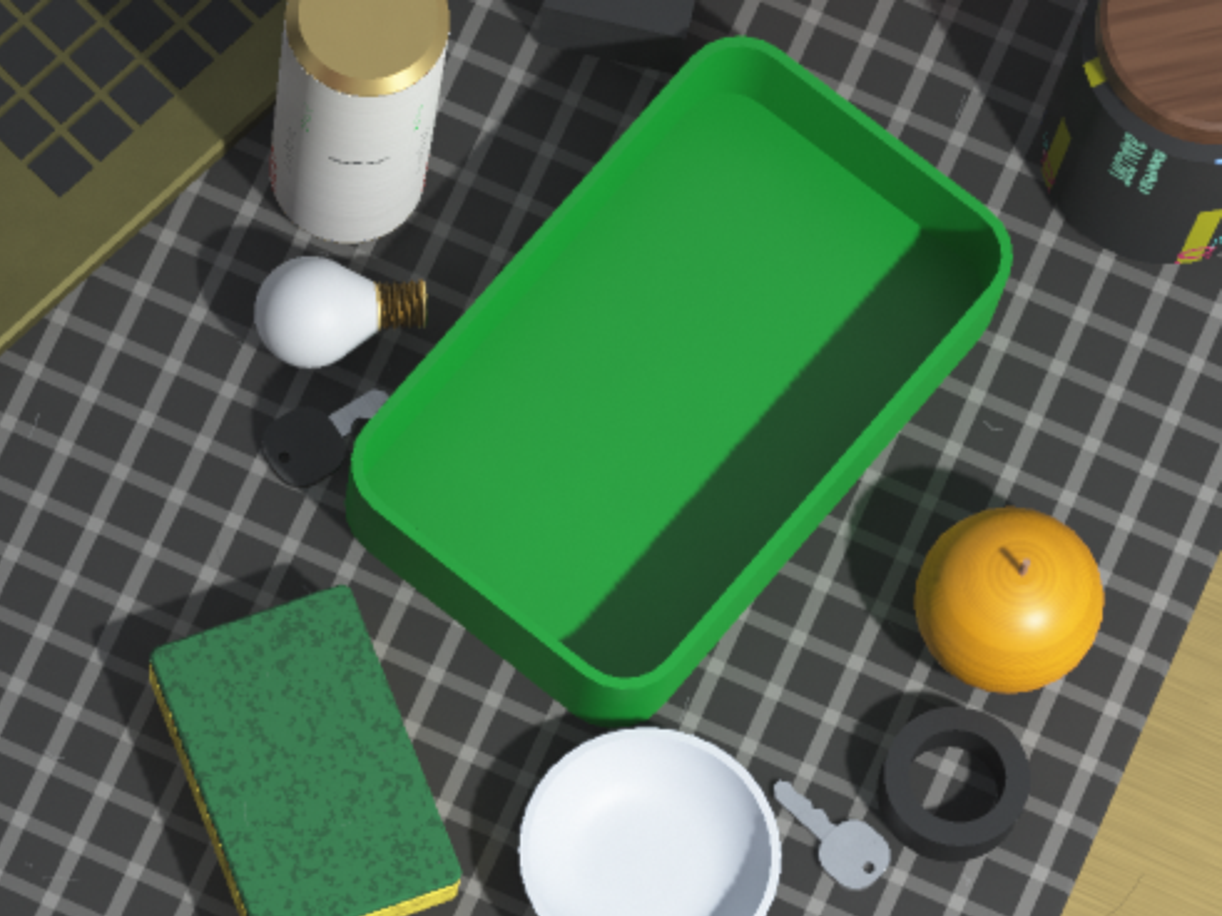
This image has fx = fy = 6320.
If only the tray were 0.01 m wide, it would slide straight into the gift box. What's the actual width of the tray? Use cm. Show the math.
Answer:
Distance: about 210.0 cm
Opposite edges: (525, 248), (830, 511)
Span in the image = sqrt((830 - 525)^2 + (511 - 248)^2) = 403 px
True span = distance * span in the image / focal length = 210.0 * 403 / 6320 = 13.4 cm
